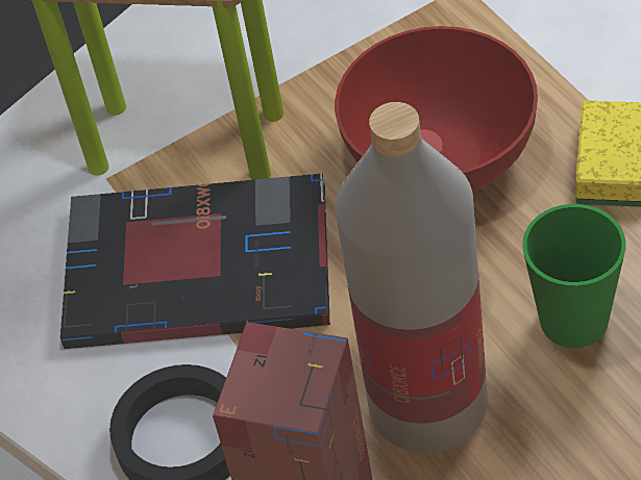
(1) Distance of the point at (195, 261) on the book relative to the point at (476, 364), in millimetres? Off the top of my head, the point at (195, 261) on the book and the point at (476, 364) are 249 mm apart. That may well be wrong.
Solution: 272 mm
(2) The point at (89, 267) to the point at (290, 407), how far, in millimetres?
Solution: 358 mm
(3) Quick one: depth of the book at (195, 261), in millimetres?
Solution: 1394 mm
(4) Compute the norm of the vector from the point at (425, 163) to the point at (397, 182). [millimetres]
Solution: 21 mm
